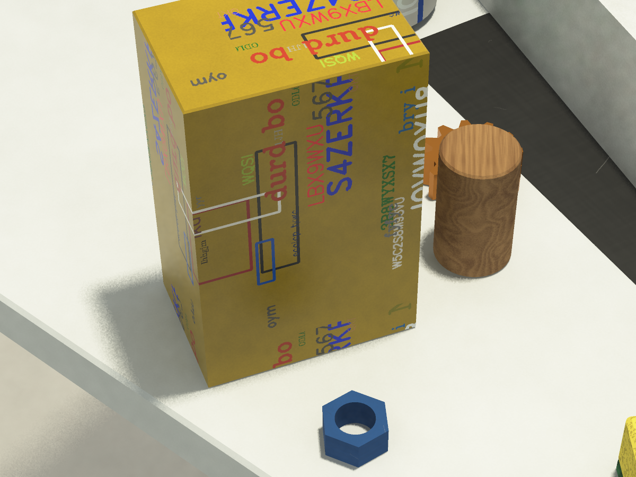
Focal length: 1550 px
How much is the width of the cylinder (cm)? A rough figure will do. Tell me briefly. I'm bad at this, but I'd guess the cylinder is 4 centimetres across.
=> It's about 3 centimetres across.
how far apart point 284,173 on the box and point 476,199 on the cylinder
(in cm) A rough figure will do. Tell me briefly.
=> About 11 centimetres, straight-line.
